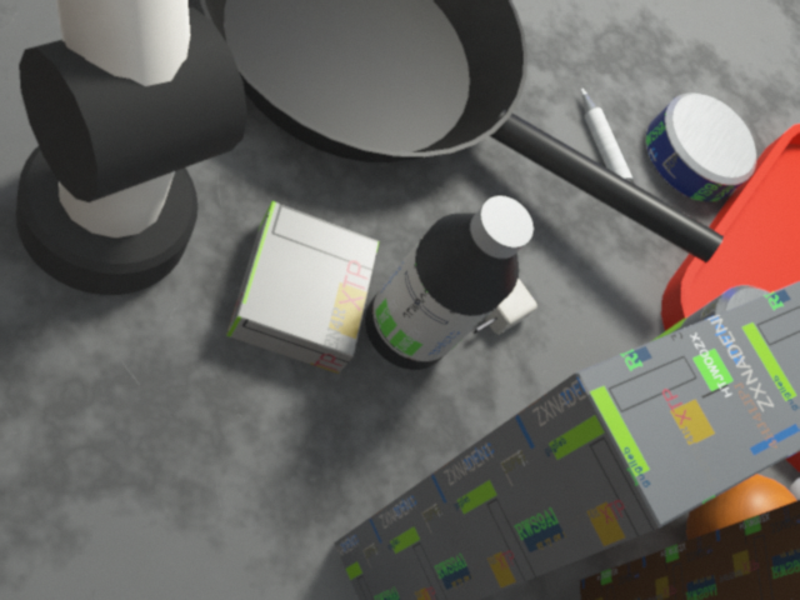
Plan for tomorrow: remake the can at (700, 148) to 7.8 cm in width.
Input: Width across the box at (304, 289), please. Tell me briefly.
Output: 7.2 cm, roughly.
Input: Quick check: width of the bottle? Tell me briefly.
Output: Somewhere near 5.6 cm.
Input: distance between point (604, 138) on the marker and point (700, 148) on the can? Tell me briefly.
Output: Roughly 7.5 cm.
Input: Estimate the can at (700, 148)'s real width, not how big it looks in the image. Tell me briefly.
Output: About 8.2 cm.
